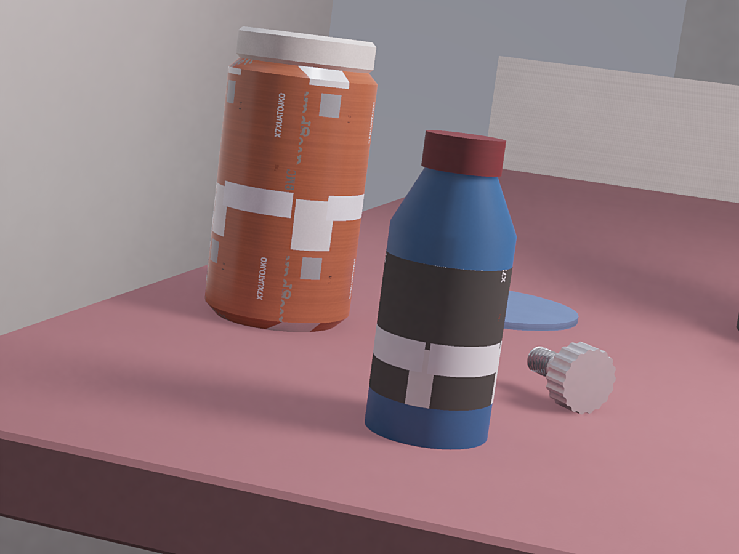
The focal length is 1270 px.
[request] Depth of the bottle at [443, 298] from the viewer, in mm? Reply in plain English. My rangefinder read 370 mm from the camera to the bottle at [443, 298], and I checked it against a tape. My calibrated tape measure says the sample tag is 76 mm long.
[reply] The depth is 370 mm.
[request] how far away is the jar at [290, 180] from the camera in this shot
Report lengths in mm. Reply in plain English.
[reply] The camera is 489 mm from the jar at [290, 180].
